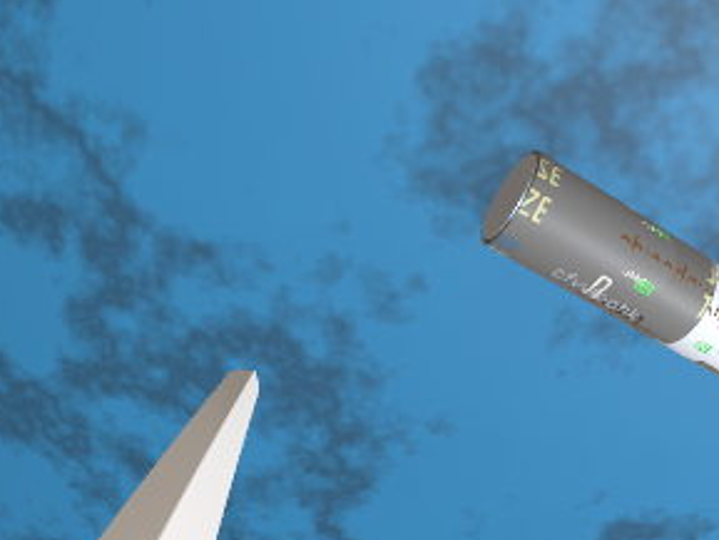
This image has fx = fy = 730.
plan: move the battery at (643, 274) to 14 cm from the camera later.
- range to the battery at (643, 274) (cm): 11.5
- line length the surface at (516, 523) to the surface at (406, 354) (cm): 5.8
